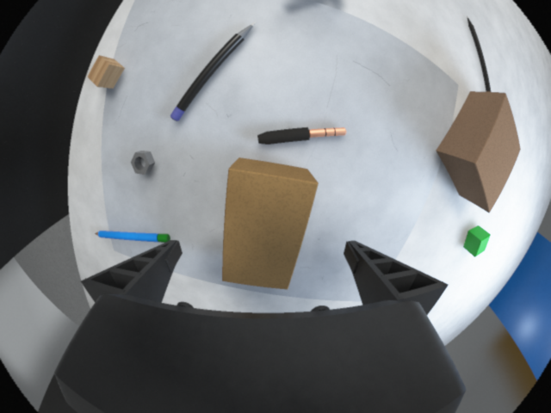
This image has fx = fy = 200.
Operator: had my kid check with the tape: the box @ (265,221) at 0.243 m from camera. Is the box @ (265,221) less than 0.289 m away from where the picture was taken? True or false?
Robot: True.
